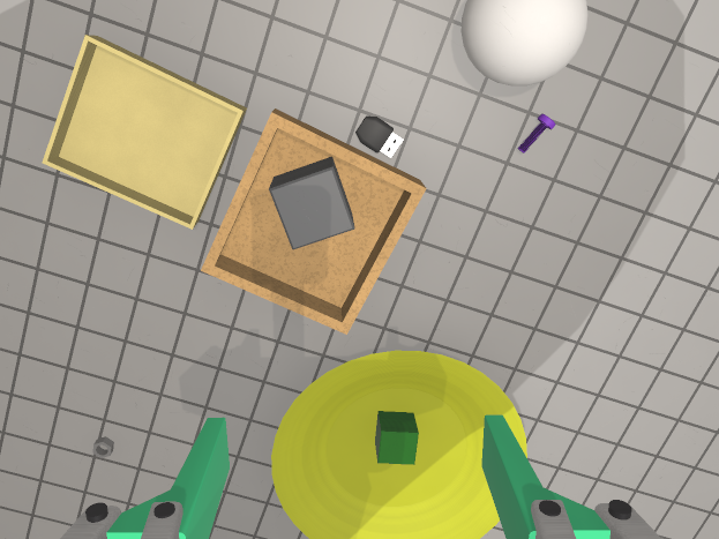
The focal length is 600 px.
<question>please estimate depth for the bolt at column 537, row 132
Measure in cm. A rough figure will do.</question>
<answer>38 centimetres</answer>
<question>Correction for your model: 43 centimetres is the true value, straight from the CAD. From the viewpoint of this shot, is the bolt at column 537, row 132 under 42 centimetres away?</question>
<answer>No</answer>
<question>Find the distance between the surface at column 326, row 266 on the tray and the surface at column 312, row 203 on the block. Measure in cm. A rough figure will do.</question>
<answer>8 centimetres</answer>
